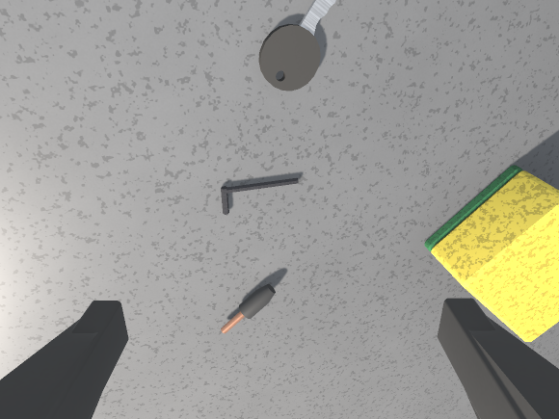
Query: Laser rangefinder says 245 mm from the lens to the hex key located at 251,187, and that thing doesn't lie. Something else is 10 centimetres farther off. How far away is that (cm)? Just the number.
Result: 34.5
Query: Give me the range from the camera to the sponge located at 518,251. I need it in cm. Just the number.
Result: 27.6
